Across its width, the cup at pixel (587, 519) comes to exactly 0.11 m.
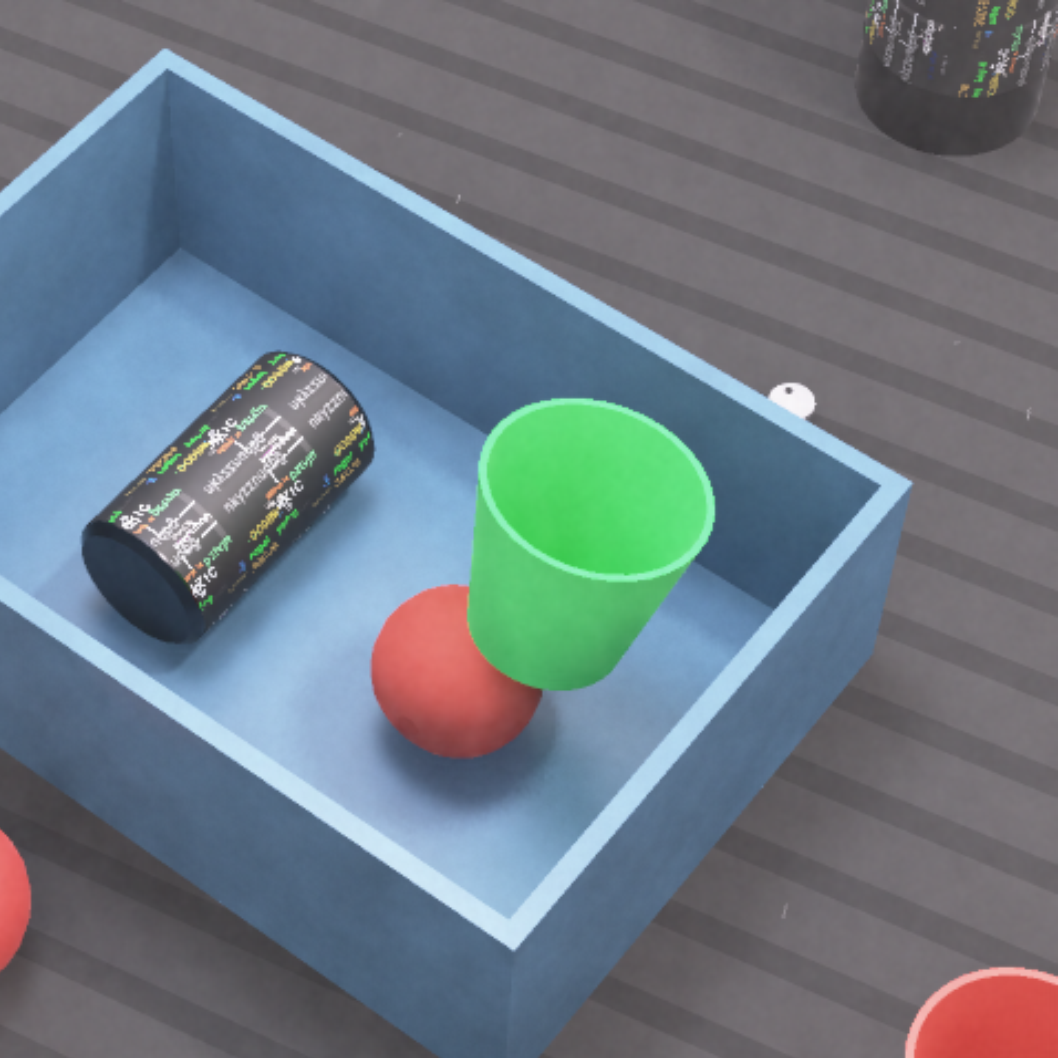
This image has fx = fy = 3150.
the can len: 0.17 m
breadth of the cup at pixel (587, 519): 0.11 m
